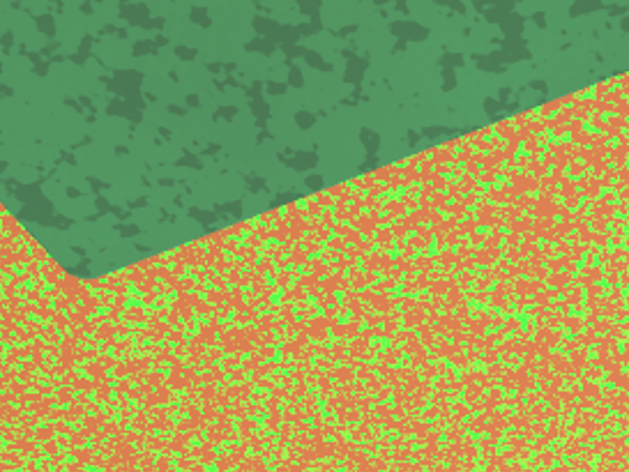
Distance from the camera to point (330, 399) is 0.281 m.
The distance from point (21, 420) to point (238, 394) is 0.054 m.
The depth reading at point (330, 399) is 0.281 m.
